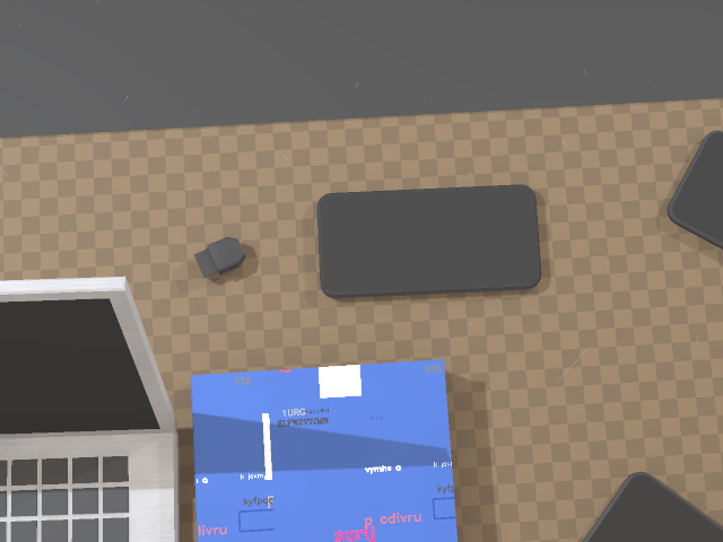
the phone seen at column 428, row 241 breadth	7 centimeters
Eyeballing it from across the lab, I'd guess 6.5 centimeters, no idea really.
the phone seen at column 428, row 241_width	7 centimeters
